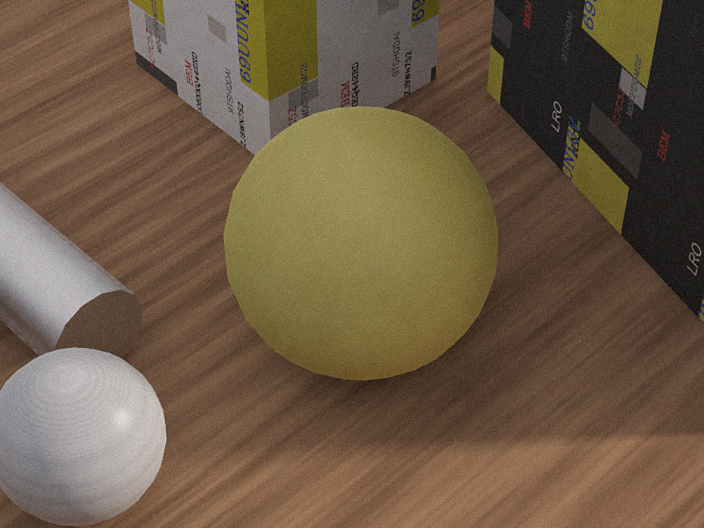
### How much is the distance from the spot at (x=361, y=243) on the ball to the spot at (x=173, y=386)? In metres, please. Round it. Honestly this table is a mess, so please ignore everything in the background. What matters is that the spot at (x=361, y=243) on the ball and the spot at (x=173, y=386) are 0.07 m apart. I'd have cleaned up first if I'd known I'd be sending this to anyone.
0.07

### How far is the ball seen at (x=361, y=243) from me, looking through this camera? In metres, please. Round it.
0.29

